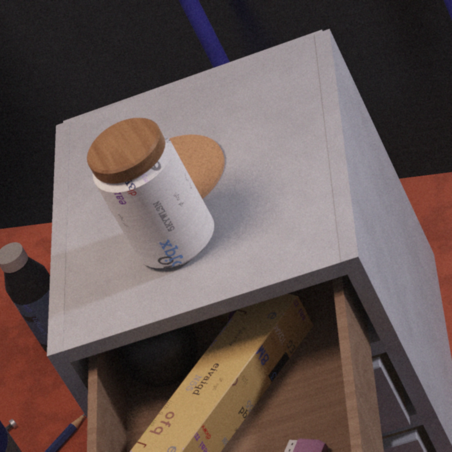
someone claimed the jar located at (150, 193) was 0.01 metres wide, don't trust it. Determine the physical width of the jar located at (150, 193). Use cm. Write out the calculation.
Distance ≈ 169.3 cm
Edges: (112, 214), (187, 172)
Size in the image = √((187 − 112)² + (214 − 172)²) = 86 px
Focal length ≈ 2110 px
Actual size = distance × size in the image / focal length = 169.3 × 86 / 2110 = 6.9 cm
